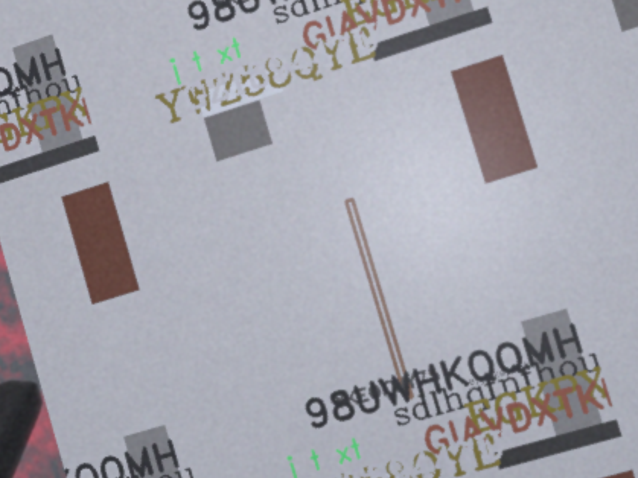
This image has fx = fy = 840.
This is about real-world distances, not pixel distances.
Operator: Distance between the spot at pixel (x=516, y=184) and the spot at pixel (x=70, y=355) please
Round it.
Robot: 13 centimeters
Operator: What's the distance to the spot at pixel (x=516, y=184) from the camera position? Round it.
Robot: 21 centimeters
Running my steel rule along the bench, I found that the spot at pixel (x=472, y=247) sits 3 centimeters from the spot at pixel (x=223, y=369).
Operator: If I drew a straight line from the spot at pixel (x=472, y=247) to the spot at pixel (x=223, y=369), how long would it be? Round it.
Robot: 3 centimeters
